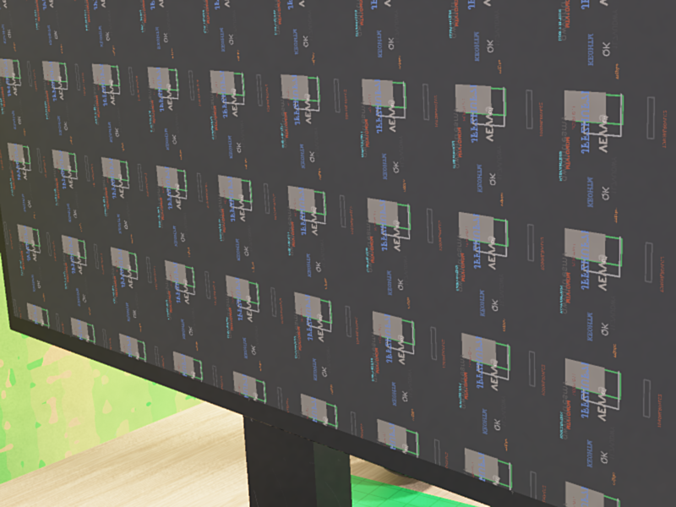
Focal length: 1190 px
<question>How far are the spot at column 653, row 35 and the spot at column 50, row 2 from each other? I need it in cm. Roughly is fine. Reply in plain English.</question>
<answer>Roughly 38 cm.</answer>
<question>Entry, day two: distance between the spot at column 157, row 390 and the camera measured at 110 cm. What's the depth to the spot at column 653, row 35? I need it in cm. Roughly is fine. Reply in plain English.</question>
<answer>The depth is 42 cm.</answer>
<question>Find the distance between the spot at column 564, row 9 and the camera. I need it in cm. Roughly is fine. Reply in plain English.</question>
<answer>The camera is 44 cm from the spot at column 564, row 9.</answer>
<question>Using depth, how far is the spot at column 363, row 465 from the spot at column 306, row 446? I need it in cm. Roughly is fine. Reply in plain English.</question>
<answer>30 cm</answer>
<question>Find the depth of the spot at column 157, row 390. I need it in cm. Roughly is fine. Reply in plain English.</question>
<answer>The depth is 110 cm.</answer>
